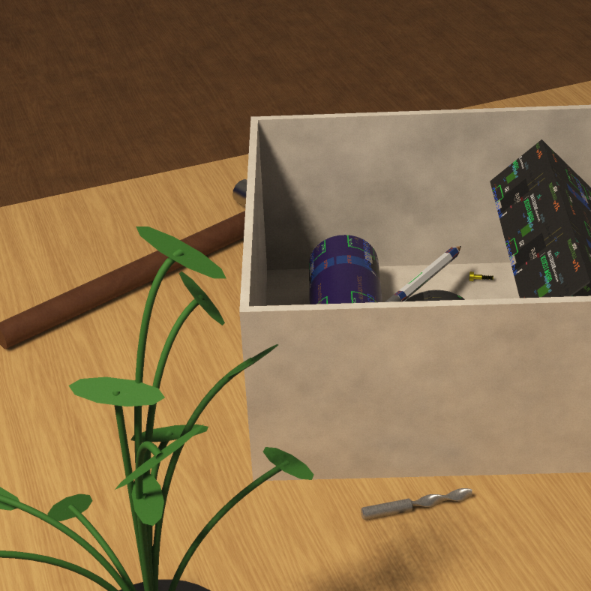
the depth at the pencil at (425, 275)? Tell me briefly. 1086 mm from the camera.
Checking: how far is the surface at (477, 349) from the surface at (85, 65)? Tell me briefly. Close to 2569 mm.
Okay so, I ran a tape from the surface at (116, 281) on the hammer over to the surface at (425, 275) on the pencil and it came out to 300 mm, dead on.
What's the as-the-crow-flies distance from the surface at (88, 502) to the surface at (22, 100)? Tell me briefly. 2508 mm
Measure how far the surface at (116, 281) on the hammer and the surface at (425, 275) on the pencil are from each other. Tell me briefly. 300 mm
